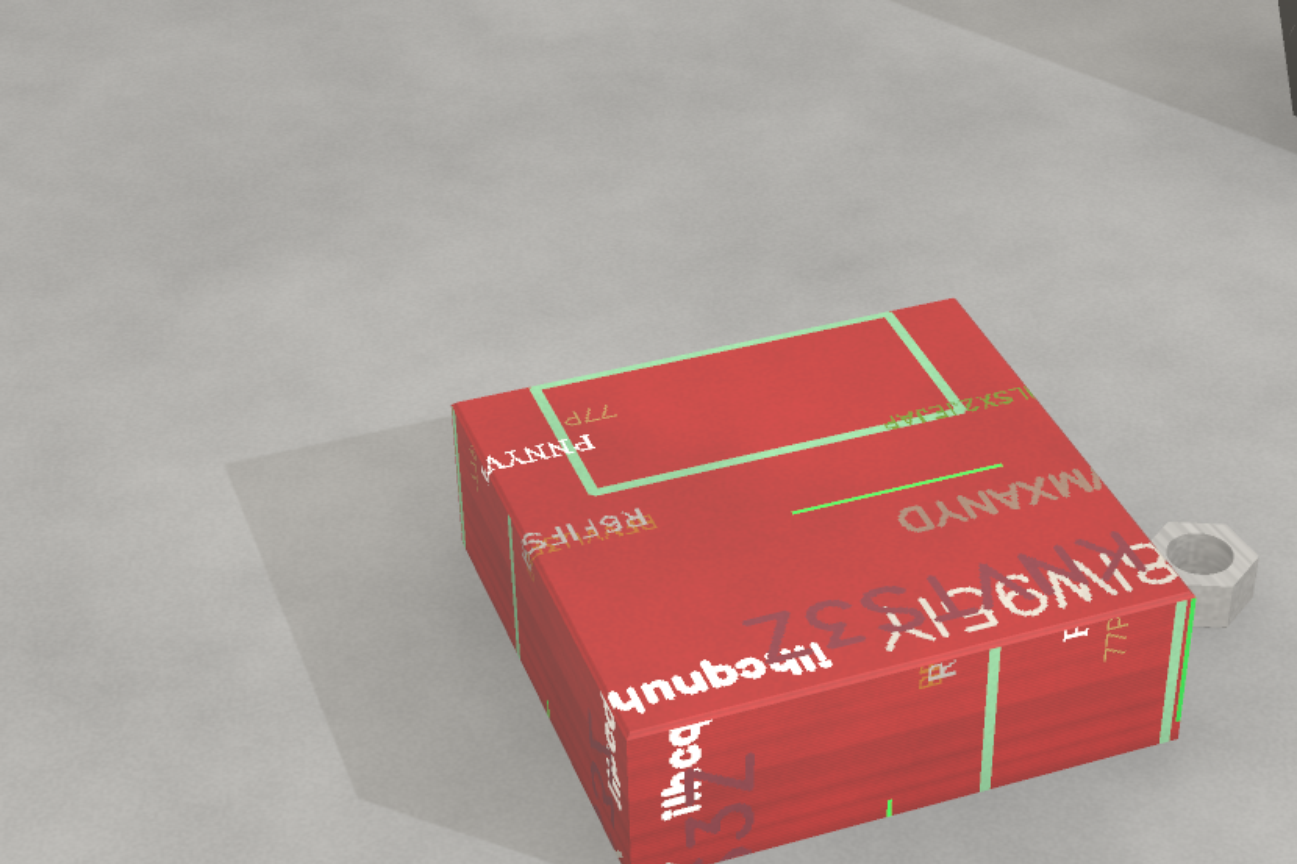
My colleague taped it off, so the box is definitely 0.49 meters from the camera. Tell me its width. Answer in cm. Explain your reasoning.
Distance = 49.0 cm (given)
Edge pixels: (517, 651), (1110, 491)
Size in pixels = sqrt((1110 - 517)^2 + (651 - 491)^2) = 614 px
Focal length ≈ 2790 px
True size = distance * size in pixels / focal length = 49.0 * 614 / 2790 = 10.8 cm
